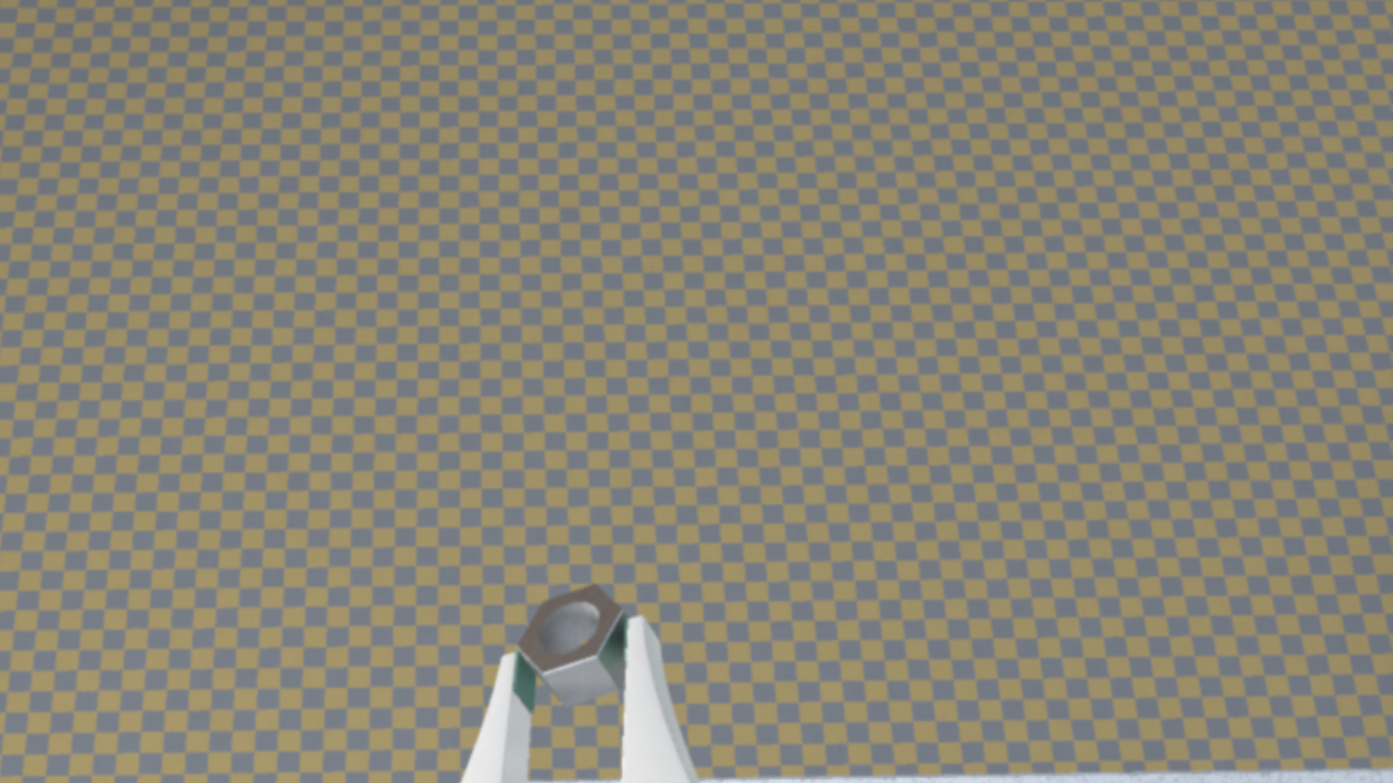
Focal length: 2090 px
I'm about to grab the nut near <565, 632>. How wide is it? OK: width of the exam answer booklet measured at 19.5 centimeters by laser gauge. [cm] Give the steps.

Distance from the camera ≈ 51.9 cm
Edges: (529, 662), (625, 631)
Apparent size = √((625 − 529)² + (662 − 631)²) = 101 px
True size = distance from the camera × apparent size ÷ focal length = 51.9 × 101 ÷ 2090 = 2.5 cm
